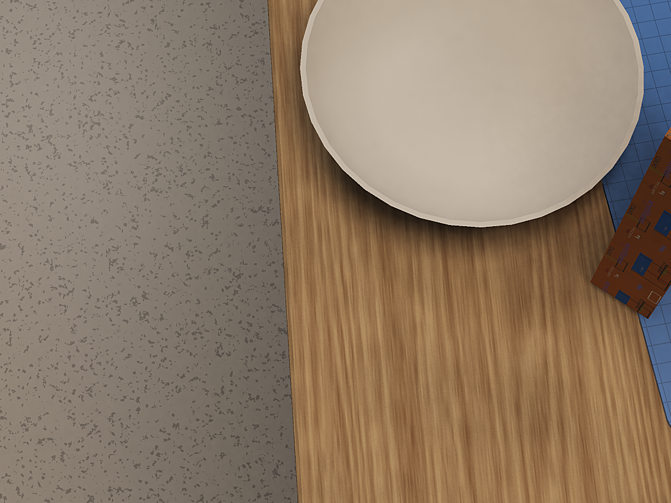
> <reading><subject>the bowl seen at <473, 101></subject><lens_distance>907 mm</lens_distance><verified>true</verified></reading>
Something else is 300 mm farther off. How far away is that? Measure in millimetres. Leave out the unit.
1207
